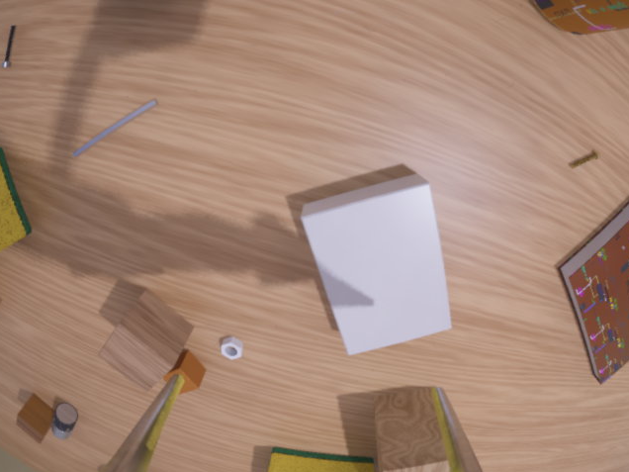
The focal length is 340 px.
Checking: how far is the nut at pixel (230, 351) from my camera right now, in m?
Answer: I'd say 0.21m.
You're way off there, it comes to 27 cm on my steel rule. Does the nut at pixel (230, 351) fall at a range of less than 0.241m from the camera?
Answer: No
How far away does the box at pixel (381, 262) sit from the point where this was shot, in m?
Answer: 0.207m from the camera.
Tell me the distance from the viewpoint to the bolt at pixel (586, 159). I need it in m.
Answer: That's 0.197m.
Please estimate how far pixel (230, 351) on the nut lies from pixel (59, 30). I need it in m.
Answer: 0.304m
